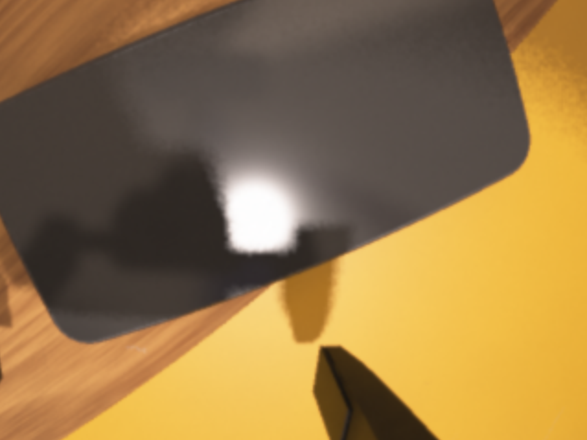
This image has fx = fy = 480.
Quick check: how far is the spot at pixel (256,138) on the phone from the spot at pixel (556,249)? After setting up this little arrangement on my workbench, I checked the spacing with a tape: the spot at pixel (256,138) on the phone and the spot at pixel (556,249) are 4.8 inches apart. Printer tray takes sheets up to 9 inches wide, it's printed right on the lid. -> 4.8 inches
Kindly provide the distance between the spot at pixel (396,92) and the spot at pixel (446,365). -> 4 inches
